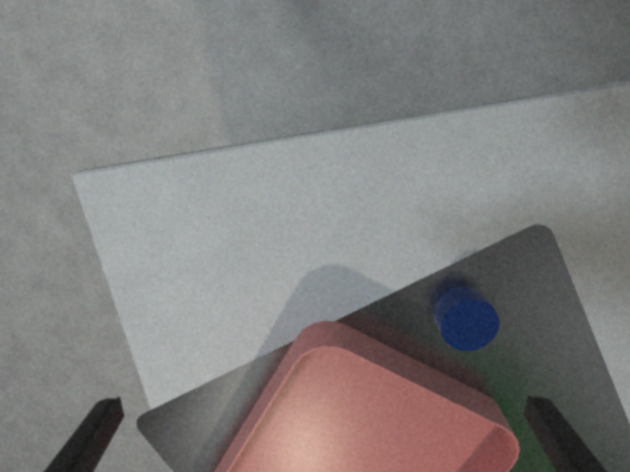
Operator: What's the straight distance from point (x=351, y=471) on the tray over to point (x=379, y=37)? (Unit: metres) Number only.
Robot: 0.902
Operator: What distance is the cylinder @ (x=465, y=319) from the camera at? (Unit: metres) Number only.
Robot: 0.369
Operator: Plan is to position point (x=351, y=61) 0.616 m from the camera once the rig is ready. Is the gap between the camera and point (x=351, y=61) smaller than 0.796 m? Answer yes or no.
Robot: No
